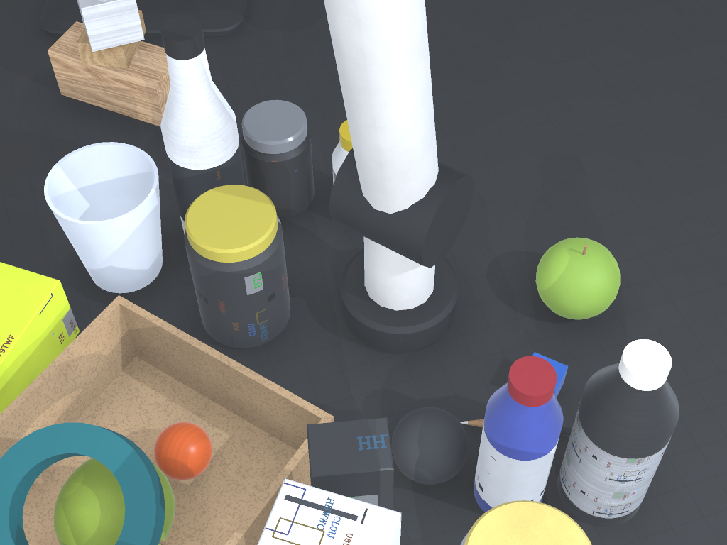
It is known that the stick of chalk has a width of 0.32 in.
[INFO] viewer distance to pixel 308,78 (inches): 41.9
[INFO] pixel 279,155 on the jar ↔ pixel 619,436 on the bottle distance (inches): 15.1
